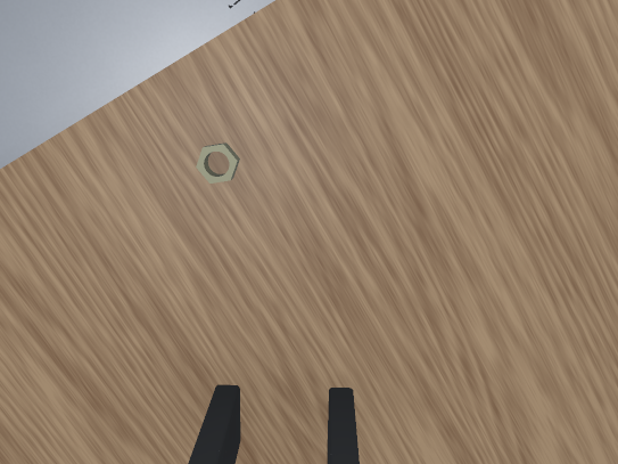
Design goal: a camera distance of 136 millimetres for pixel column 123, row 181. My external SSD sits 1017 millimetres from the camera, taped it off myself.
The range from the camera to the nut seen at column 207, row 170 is 151 millimetres.
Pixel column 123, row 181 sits 156 millimetres from the camera.
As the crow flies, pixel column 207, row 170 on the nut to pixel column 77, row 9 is 53 millimetres.
